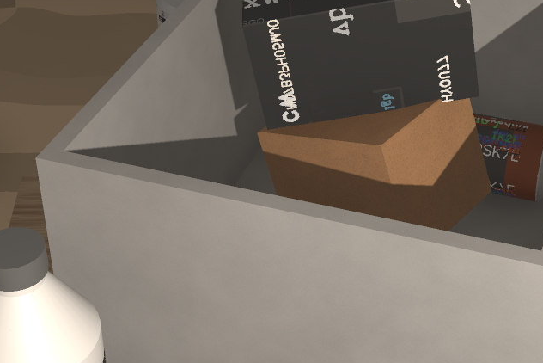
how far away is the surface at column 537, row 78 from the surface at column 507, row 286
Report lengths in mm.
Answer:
388 mm
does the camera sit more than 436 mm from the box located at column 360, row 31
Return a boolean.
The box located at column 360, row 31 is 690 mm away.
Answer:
true
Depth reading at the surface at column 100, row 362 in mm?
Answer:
571 mm
